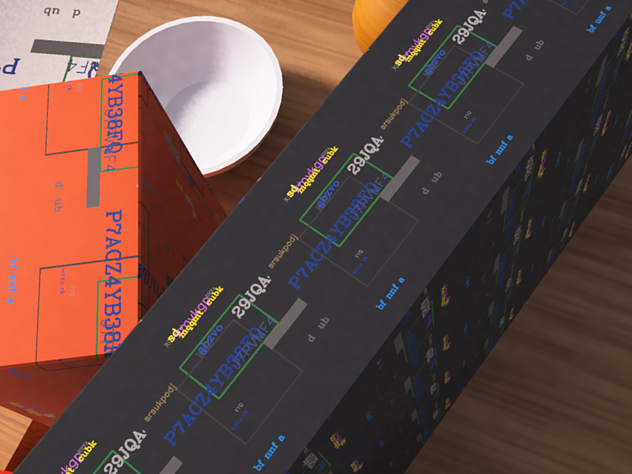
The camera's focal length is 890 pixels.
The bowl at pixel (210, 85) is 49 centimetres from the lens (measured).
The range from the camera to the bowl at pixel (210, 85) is 49 centimetres.
